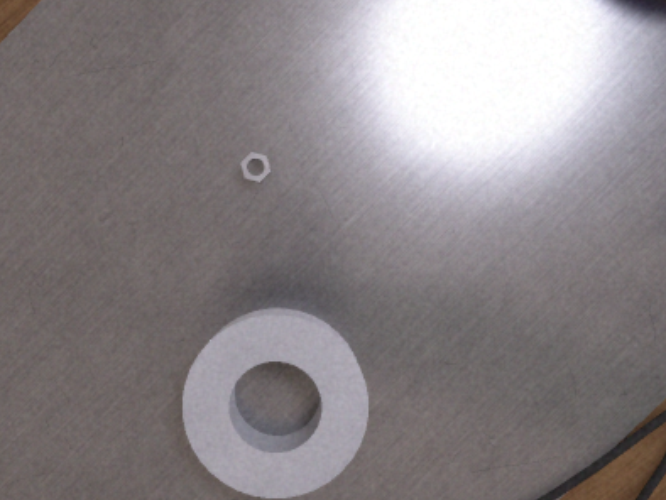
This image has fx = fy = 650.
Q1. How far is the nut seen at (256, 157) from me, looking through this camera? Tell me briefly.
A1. The camera sees the nut seen at (256, 157) at a depth of 23.3 centimetres.

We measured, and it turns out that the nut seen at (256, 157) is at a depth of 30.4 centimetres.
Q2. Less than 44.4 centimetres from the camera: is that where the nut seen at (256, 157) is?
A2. yes

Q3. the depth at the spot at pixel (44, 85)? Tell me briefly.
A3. Seen from the camera, the spot at pixel (44, 85) lies at a depth of 30.5 centimetres.

